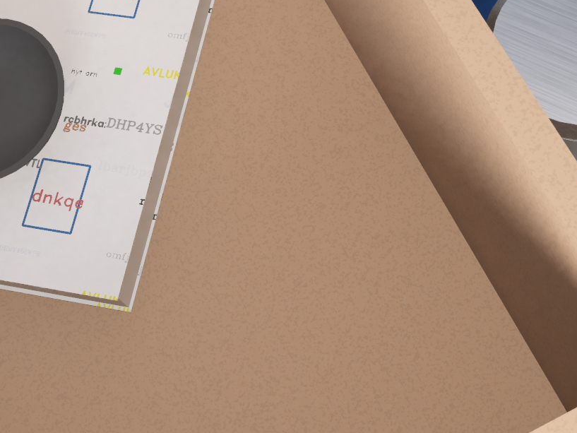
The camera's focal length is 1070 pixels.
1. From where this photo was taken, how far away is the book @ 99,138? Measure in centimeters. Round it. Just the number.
50
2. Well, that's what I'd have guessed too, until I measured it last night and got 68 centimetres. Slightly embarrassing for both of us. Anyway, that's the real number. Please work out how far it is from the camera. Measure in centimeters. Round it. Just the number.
68
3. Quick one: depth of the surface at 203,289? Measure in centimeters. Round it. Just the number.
67
